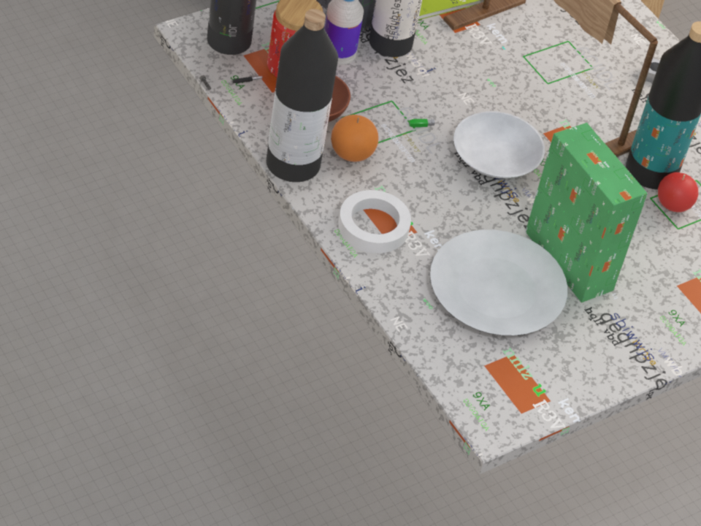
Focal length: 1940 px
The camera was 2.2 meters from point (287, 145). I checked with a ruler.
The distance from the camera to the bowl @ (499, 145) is 2.32 meters.
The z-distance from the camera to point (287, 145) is 2.2 meters.
